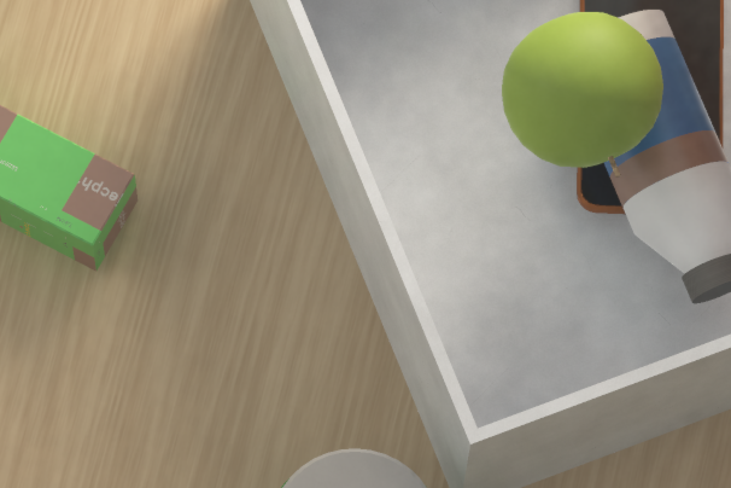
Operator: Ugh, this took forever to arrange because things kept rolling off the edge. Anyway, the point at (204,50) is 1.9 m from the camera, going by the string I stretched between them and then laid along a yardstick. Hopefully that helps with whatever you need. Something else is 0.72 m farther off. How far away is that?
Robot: 2.62 m.
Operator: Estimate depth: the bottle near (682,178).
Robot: 1.81 m.
